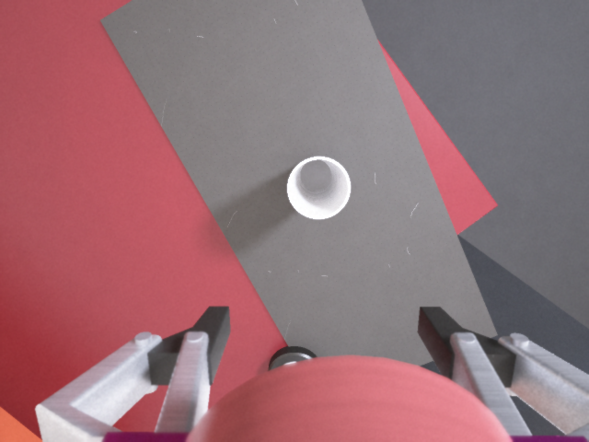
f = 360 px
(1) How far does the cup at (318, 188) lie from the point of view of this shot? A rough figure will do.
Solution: 52 cm
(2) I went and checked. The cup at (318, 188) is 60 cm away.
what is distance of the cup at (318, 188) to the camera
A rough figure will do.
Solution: 60 cm
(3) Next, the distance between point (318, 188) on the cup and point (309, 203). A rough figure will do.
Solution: 8 cm
